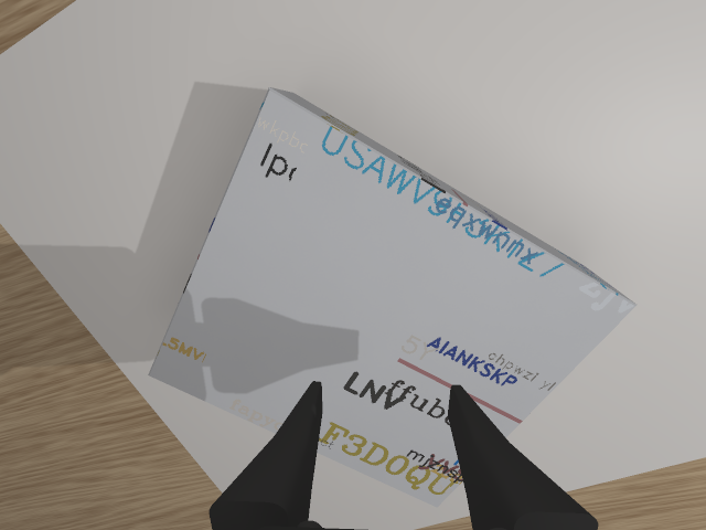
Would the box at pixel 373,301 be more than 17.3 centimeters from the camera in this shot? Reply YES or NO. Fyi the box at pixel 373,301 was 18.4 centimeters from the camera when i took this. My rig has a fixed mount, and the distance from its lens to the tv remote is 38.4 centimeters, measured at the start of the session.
YES

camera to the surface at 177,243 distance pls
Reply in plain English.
Measured from the camera, the surface at 177,243 is 23.3 centimeters away.

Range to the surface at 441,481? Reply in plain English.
The surface at 441,481 is at a depth of 22.6 centimeters.

